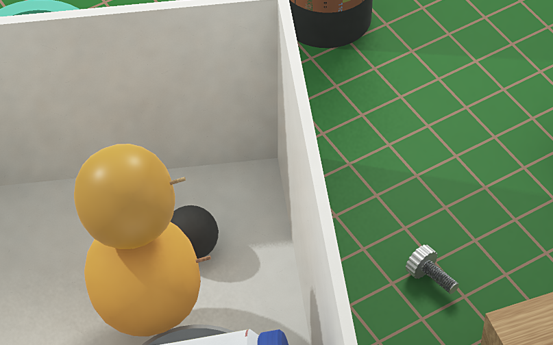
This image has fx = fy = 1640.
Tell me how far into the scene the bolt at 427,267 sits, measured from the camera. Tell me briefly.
Estimated at 116.6 cm.
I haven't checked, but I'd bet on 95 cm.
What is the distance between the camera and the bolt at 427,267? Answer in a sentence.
It's about 116.6 cm away.
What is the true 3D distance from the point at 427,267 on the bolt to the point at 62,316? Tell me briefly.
~26.1 cm
